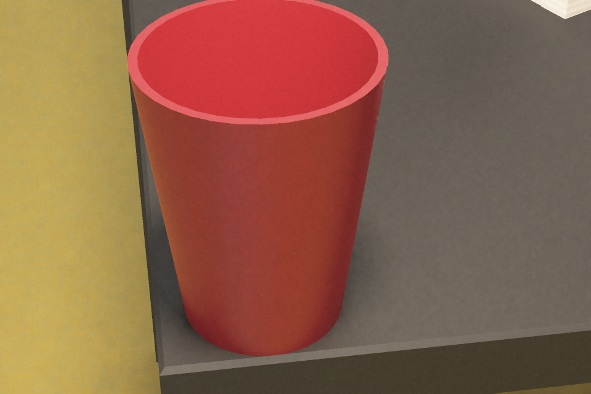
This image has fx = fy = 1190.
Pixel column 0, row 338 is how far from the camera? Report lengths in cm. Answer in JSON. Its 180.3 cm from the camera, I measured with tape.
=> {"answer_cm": 180.3}
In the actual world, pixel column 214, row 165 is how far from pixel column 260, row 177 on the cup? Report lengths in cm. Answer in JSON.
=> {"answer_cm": 1.5}
